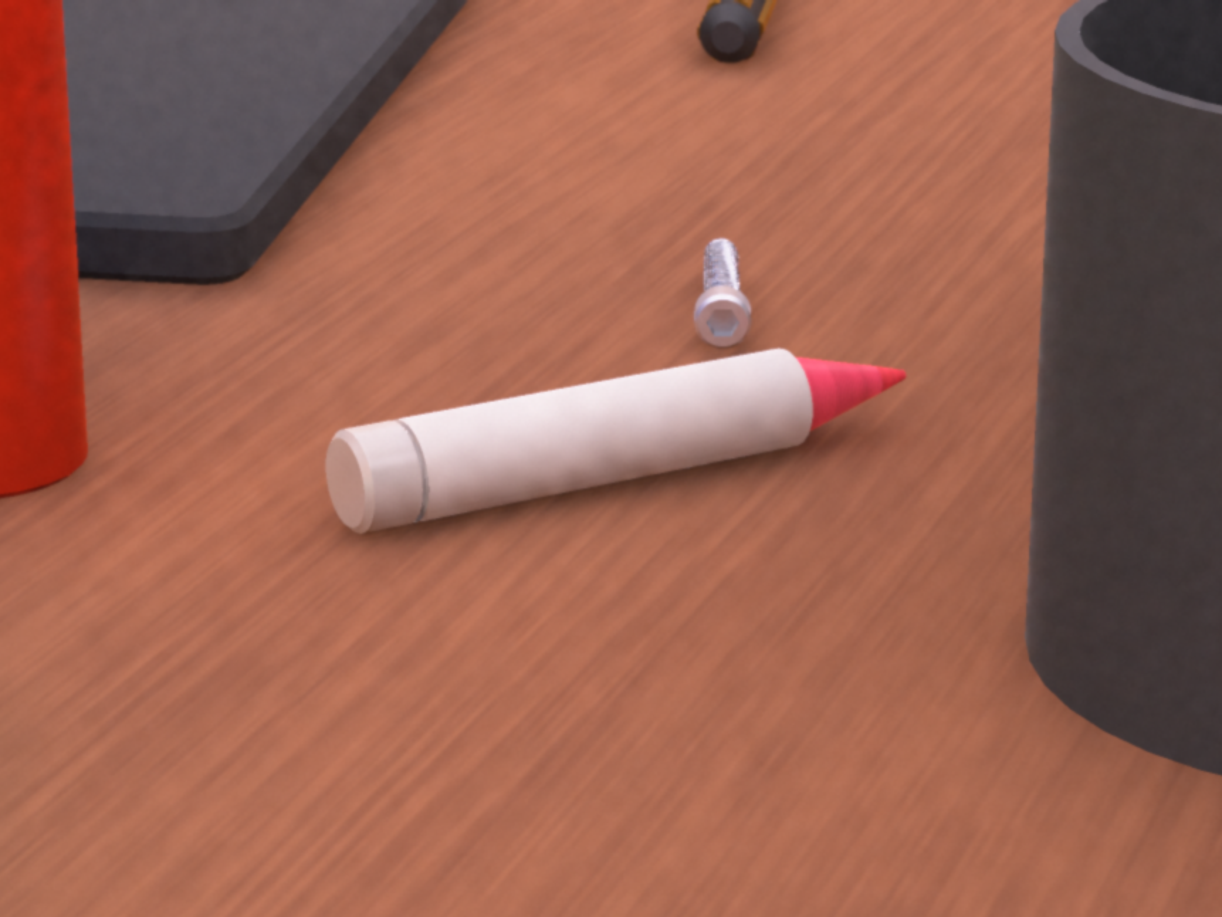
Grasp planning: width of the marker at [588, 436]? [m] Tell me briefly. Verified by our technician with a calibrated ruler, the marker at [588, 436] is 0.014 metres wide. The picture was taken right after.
Using the given value, 0.014 meters.
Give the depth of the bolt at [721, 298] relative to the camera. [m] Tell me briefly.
The depth is 0.557 meters.
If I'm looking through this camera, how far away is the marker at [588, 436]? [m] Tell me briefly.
It's 0.495 meters away.
